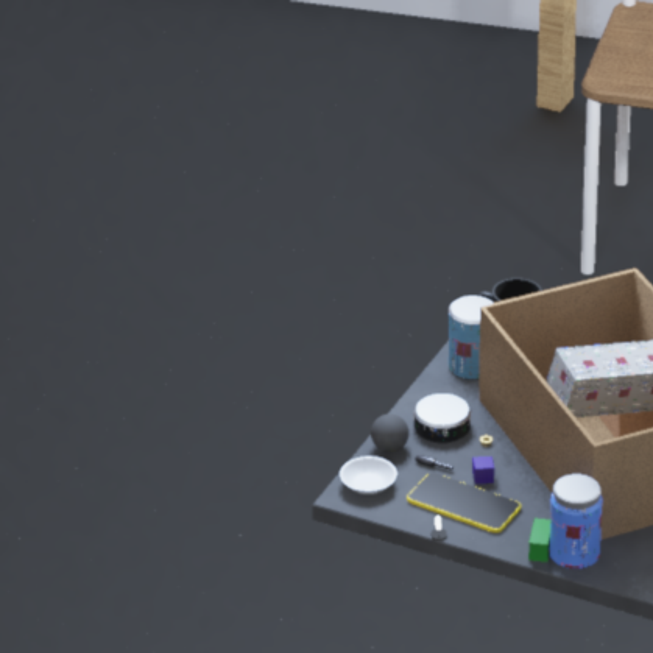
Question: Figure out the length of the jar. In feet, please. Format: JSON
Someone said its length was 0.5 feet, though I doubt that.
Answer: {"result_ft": 0.4}

